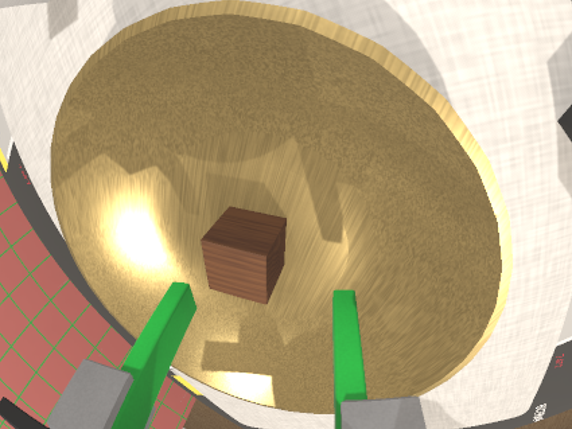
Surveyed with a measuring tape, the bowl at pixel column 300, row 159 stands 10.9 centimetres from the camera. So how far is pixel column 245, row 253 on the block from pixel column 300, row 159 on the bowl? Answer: 4 centimetres
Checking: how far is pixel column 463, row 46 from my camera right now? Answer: 7.4 centimetres
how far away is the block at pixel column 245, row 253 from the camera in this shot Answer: 10.5 centimetres
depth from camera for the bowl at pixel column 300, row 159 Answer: 10.9 centimetres
